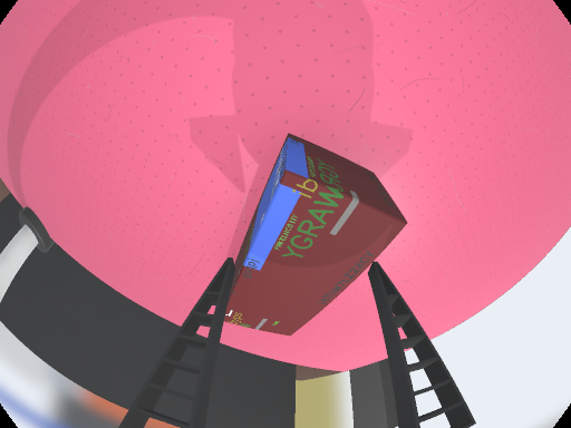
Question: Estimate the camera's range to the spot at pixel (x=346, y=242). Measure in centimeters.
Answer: Maybe 9.5 centimeters.

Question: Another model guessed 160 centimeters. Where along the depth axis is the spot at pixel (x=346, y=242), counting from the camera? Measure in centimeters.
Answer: It's about 9.5 centimeters away.

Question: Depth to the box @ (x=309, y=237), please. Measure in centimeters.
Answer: Close to 9.4 centimeters.

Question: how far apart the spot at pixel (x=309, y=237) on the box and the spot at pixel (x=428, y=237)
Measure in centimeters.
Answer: I get 14.3 centimeters.

